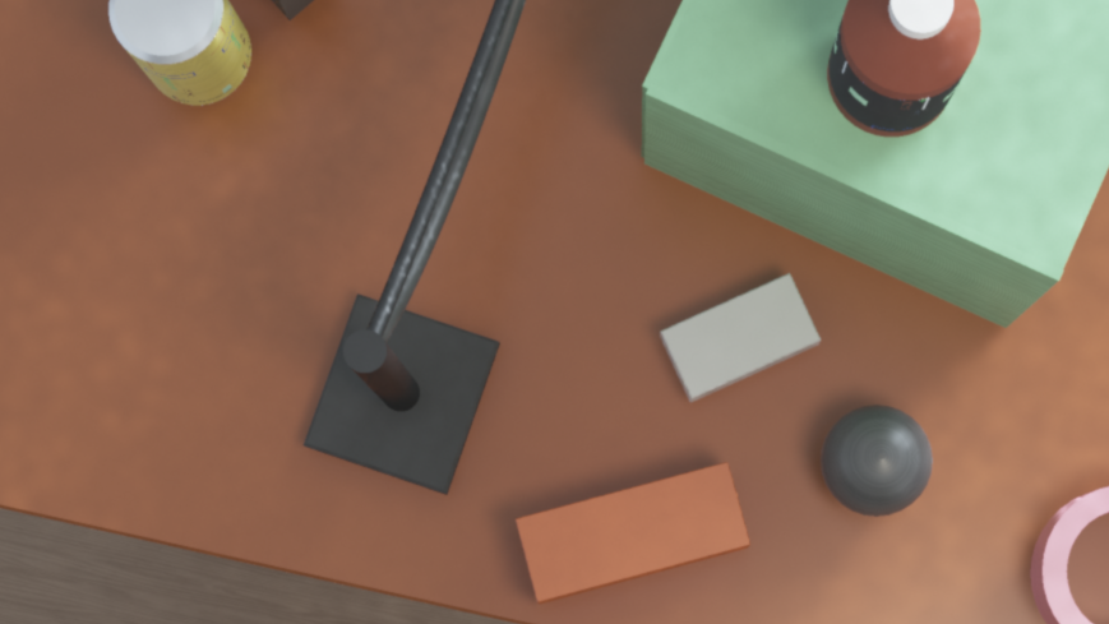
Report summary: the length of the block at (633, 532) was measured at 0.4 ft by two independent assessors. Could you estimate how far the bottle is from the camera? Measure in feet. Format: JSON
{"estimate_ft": 4}

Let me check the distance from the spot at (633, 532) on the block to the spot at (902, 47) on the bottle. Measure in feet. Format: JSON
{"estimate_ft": 1.2}

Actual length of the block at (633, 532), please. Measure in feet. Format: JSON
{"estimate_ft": 0.4}

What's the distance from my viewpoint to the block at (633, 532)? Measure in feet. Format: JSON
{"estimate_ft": 4.8}

